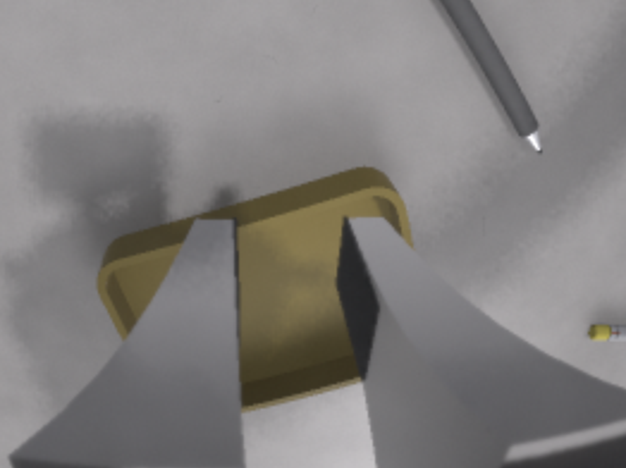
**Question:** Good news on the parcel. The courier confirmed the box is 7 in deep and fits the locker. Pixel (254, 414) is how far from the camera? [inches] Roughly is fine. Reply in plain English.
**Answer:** The camera depth at pixel (254, 414) is 12 in.

